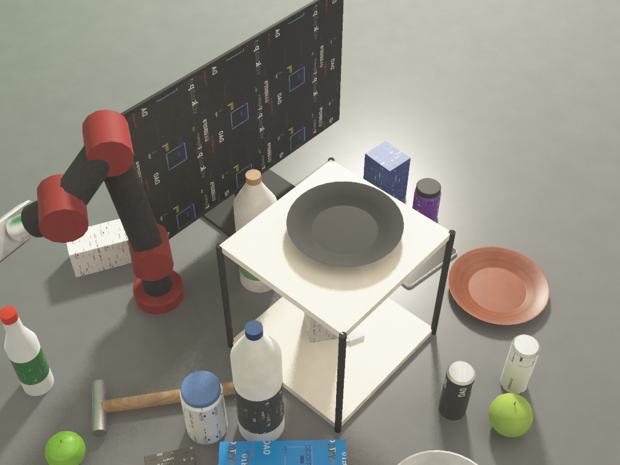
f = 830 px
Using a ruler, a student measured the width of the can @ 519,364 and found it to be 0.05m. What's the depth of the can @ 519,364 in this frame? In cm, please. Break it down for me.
Physical size ≈ 5.0 cm (your figure)
Endpoints: (506, 360), (533, 368)
Size in pixels = √((533 − 506)² + (368 − 360)²) = 28 px
Distance from the camera = focal length × physical size / size in pixels = 830 × 5.0 / 28 = 148.2 cm
